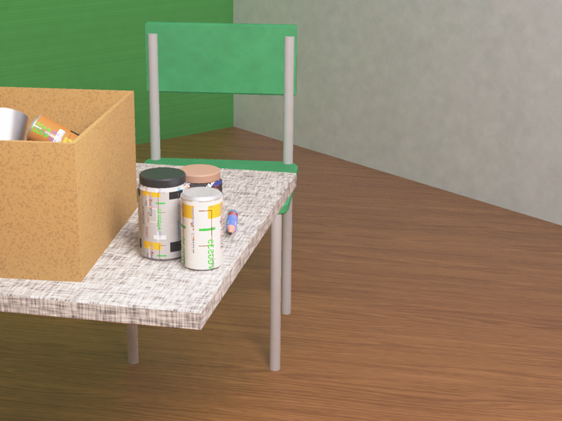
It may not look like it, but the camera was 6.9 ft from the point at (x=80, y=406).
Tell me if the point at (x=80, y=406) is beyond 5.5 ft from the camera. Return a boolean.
True
